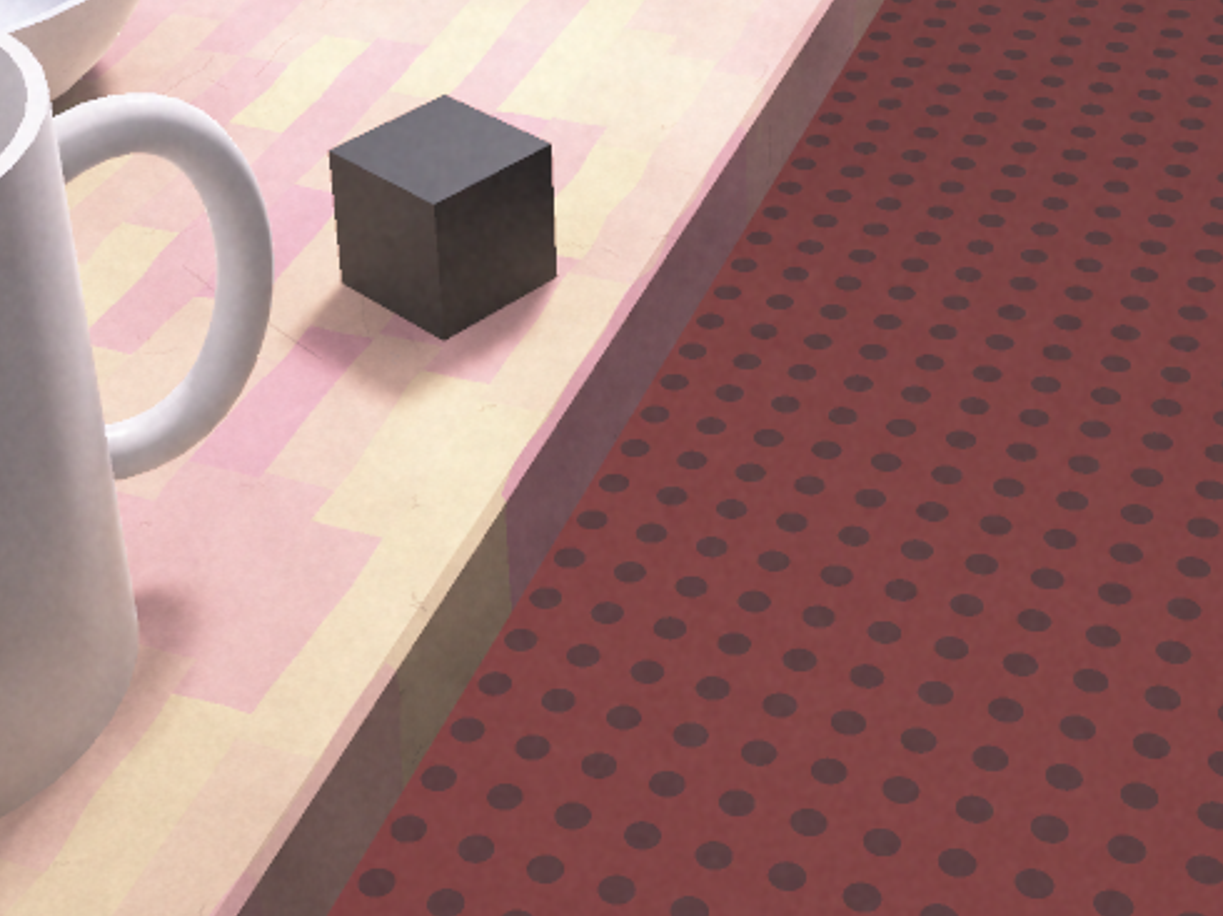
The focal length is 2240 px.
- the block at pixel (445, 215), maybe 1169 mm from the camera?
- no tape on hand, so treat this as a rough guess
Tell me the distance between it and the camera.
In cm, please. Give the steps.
True span ≈ 4.4 cm
Opposite edges: (338, 228), (552, 207)
Span in the image = √((552 - 338)² + (228 - 207)²) = 215 px
Distance = focal length × true span / span in the image = 2240 × 4.4 / 215 = 45.8 cm
